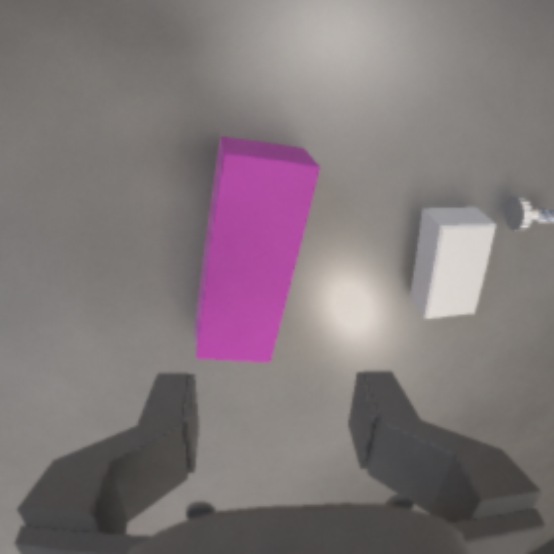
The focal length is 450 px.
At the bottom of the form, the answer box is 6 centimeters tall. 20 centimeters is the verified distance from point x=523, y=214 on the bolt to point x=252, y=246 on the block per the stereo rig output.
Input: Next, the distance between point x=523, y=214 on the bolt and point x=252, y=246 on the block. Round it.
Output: 20 centimeters
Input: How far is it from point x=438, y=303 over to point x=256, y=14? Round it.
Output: about 23 centimeters
